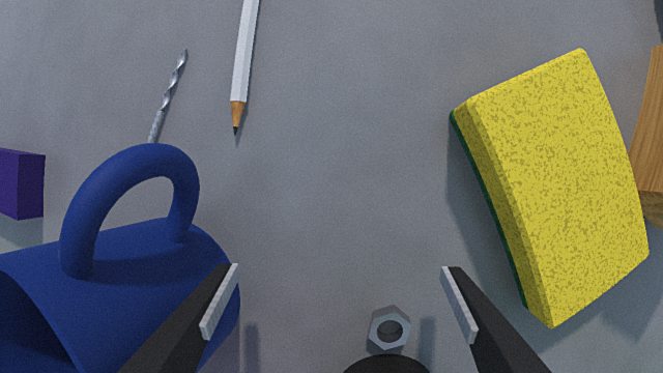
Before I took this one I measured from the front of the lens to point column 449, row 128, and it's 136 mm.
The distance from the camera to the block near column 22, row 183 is 142 mm.
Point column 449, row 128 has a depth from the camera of 136 mm.
